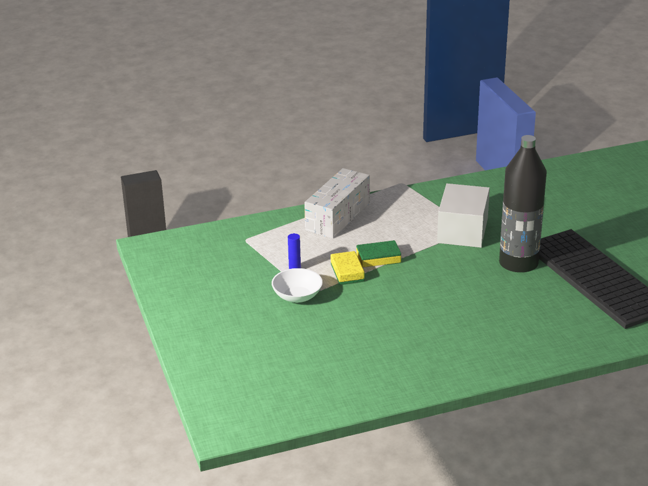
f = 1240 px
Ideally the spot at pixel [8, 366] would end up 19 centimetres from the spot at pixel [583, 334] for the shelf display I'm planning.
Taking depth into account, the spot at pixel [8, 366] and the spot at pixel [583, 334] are 208 centimetres apart.
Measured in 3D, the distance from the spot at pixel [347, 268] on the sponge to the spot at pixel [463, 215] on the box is 30 centimetres.
